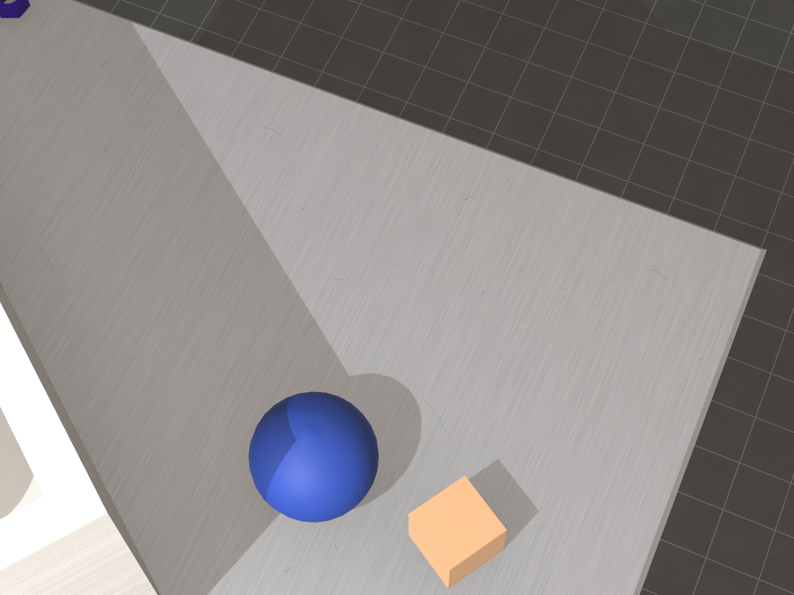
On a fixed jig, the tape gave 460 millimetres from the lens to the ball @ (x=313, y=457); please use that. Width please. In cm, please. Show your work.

Distance from the camera = 46.0 cm (given)
Edge pixels: (267, 502), (359, 411)
Size in the image = √((359 − 267)² + (502 − 411)²) = 129 px
Focal length ≈ 1430 px
Actual size = distance from the camera × size in the image / focal length = 46.0 × 129 / 1430 = 4.1 cm
